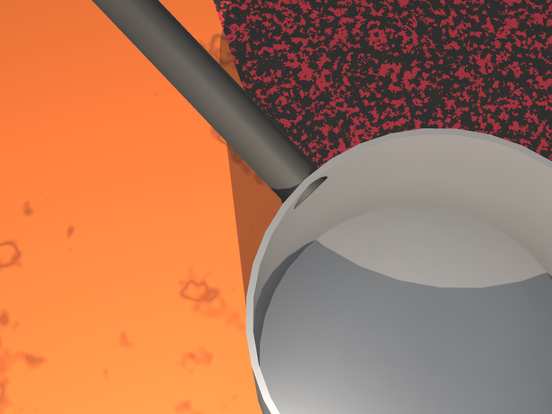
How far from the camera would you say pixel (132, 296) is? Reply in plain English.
Looks like 23.1 in.
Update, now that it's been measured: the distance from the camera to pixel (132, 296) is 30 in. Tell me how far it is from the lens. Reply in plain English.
I'll go with the given 30 in.
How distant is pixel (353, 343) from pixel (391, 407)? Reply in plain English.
Straight line: 1.8 in.
